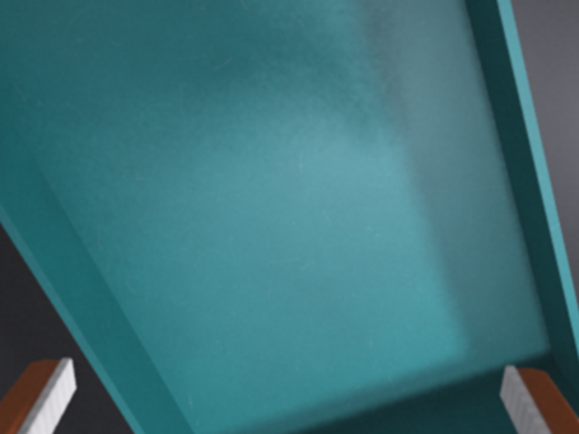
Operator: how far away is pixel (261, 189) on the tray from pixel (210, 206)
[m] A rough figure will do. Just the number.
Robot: 0.02
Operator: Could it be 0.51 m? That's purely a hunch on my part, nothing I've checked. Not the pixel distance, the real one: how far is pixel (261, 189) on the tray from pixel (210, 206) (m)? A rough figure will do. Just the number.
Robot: 0.02
